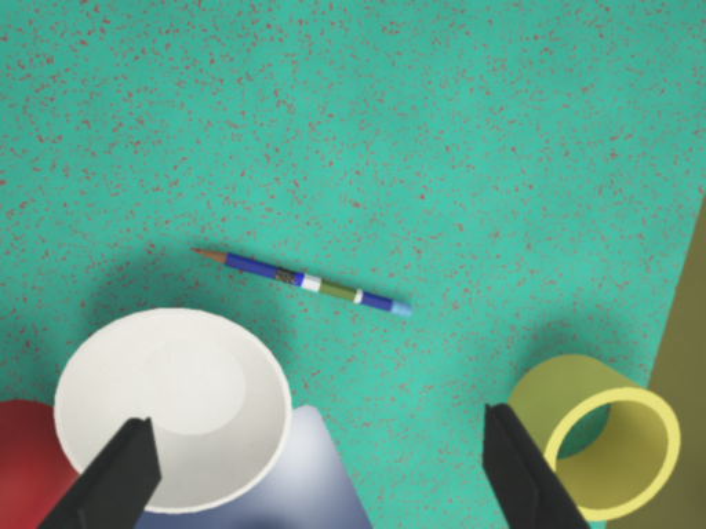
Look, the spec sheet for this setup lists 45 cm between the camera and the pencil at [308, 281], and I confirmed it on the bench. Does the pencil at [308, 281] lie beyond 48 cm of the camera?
Nope

